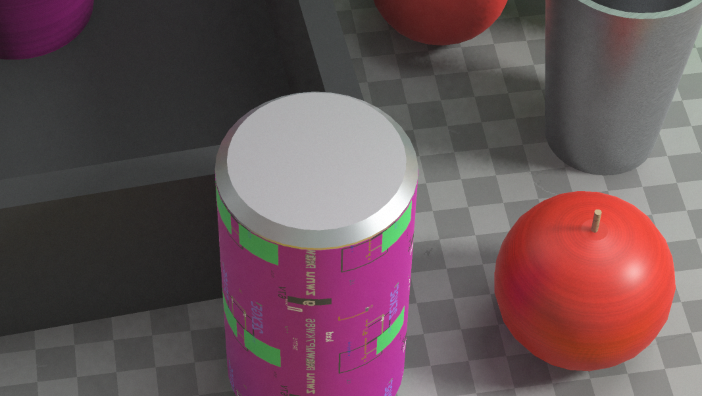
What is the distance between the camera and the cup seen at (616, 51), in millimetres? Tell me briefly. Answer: Somewhere near 668 mm.
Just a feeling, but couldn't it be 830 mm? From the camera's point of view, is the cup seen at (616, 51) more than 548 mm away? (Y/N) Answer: Y.
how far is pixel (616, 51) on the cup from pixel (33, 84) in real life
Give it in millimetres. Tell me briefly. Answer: My estimate is 250 mm.
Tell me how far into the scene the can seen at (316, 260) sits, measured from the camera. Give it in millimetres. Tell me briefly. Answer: The camera is 567 mm from the can seen at (316, 260).
